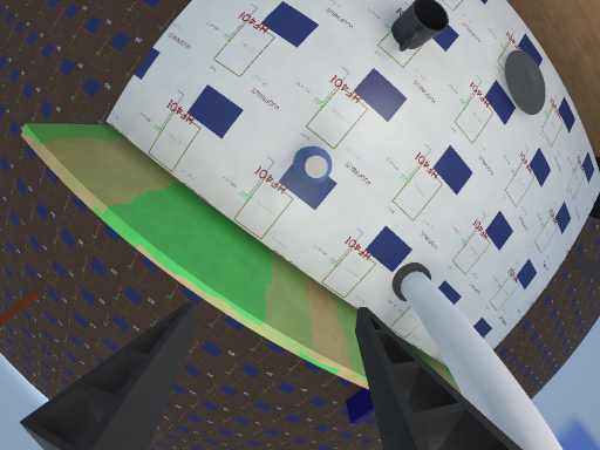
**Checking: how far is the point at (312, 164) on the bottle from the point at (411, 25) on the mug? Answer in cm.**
Approximately 31 cm.

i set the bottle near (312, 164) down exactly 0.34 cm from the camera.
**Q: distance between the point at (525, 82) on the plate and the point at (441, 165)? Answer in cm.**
Approximately 35.3 cm.

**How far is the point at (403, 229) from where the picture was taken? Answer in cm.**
Approximately 52.7 cm.

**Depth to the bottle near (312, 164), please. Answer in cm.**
About 34.9 cm, going by the photo. Is 0.34 cm a typo?

